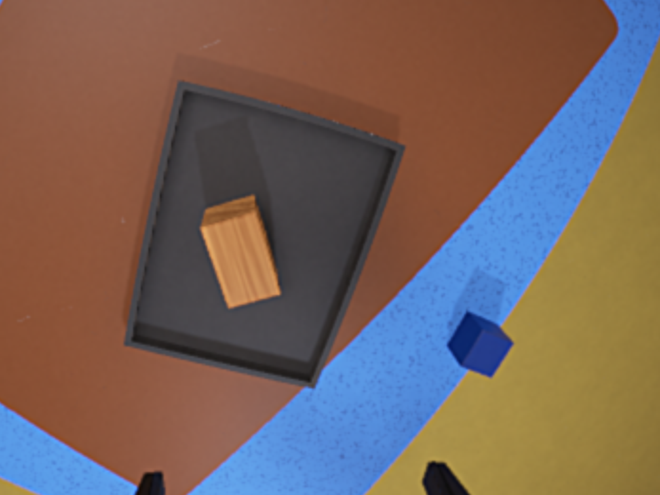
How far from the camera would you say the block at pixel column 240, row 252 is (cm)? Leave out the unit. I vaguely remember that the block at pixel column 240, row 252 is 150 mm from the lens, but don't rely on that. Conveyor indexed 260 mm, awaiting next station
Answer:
20.1
